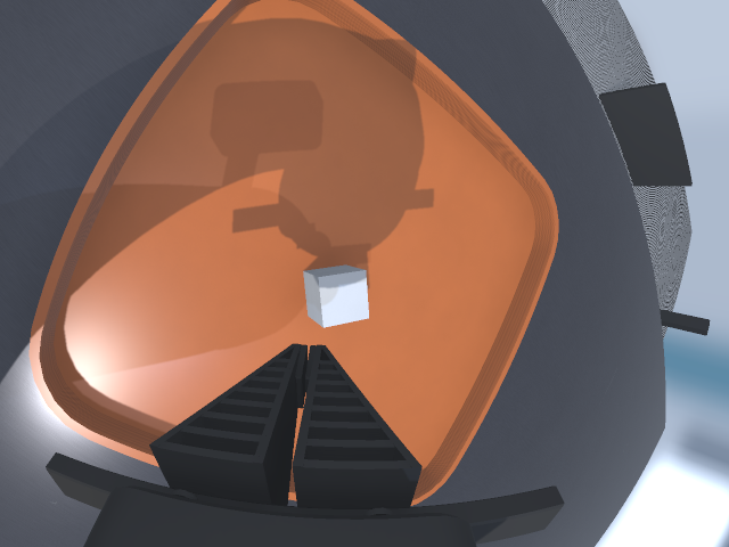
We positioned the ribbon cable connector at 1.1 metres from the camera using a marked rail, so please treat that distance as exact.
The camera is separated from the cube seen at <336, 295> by 0.188 metres.
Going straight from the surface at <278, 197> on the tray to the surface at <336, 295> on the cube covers 0.066 metres.
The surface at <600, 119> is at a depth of 0.359 metres.
